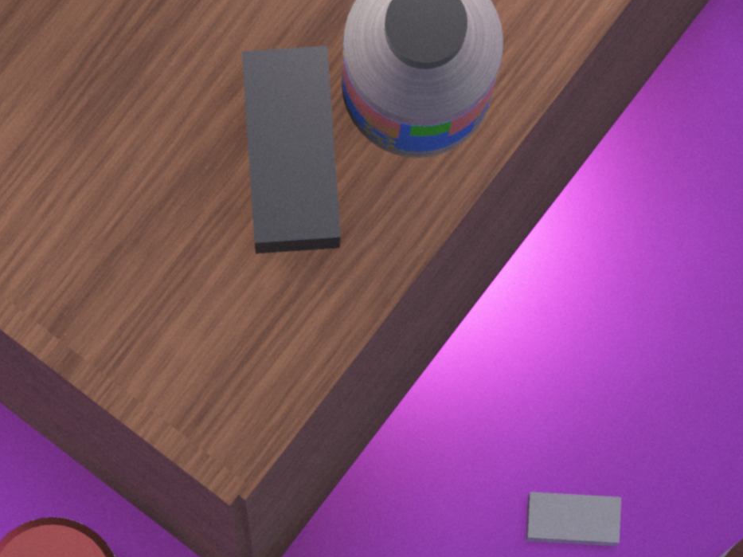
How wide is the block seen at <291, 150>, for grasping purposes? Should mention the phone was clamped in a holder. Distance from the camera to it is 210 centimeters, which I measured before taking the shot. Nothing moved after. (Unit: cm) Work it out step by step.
Depth = 210.0 cm (your figure)
Opposite edges: (248, 152), (334, 146)
Span in the image = sqrt((334 - 248)**2 + (152 - 146)**2) = 86 px
Focal length ~ 4520 px
Actual span = depth * span in the image / focal length = 210.0 * 86 / 4520 = 4.0 cm
